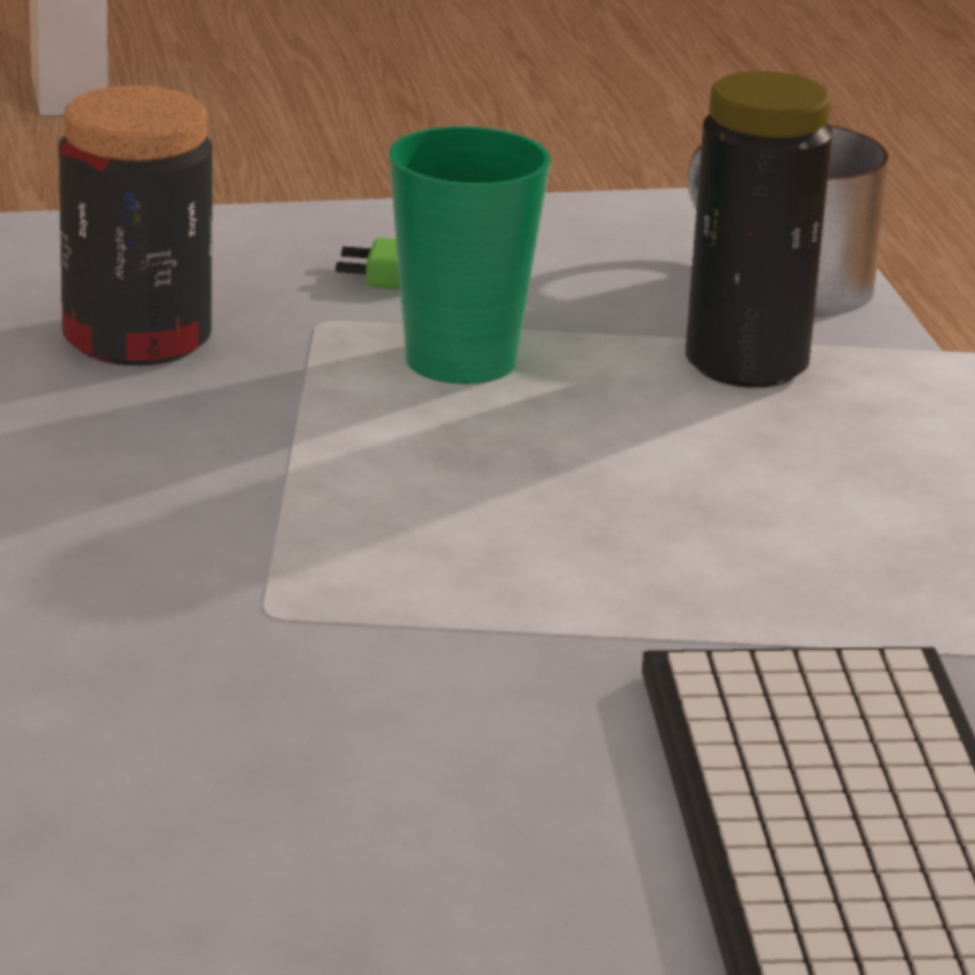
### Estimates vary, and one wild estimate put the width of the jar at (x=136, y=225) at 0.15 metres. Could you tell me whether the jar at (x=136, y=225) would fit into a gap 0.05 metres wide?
no

